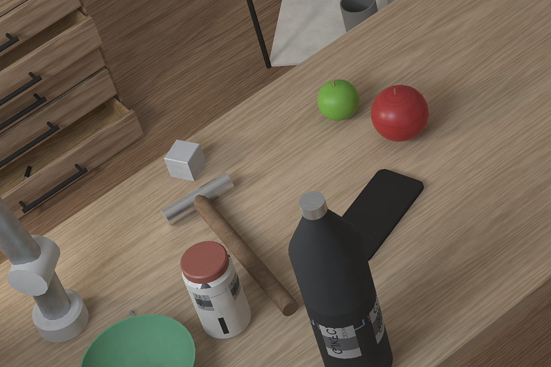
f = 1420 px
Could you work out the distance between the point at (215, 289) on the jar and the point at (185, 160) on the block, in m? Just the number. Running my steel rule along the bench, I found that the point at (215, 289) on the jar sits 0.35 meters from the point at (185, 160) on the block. 0.35
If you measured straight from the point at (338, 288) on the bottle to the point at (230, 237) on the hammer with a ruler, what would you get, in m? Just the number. 0.39
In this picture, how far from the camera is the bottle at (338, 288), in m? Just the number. 1.77
